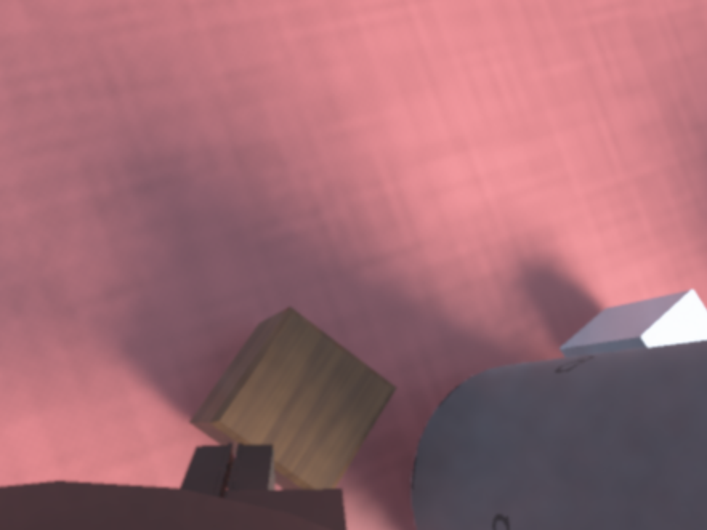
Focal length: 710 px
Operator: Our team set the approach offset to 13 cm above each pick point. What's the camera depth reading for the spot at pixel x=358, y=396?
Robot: 15.1 cm
